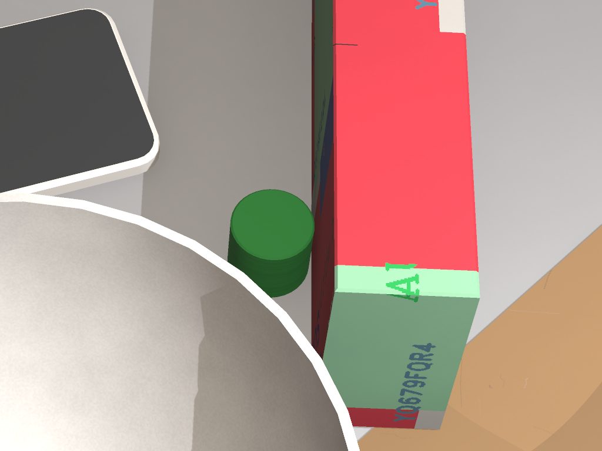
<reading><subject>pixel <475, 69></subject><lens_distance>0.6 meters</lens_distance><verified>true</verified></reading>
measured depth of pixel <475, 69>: 0.6 meters.
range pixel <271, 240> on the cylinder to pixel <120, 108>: 0.07 meters.
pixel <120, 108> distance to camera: 0.57 meters.
